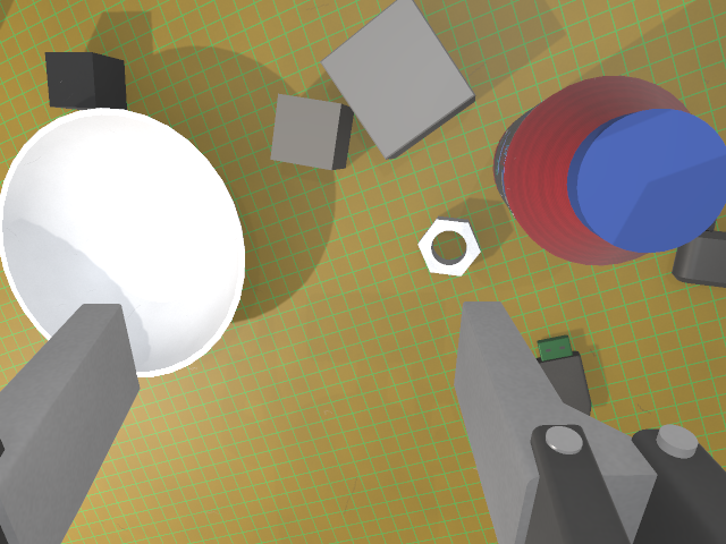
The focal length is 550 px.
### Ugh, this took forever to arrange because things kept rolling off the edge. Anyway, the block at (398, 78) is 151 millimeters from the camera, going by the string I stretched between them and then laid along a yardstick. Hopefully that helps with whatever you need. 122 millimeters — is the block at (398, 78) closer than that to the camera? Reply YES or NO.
NO.

